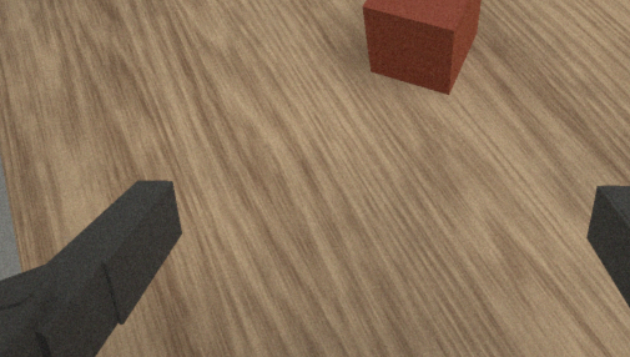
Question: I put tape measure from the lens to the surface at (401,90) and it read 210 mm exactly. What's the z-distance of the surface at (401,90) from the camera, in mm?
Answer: 210 mm

